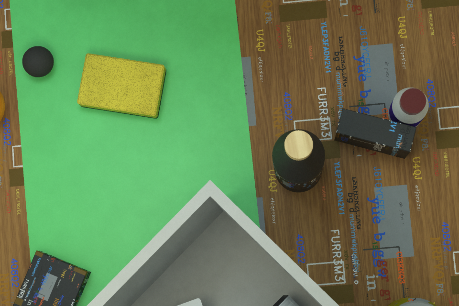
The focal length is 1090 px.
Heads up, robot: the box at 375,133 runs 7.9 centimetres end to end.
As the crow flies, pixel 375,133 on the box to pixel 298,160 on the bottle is 15.7 centimetres.
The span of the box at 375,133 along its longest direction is 7.9 centimetres.
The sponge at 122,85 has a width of 6.1 centimetres.
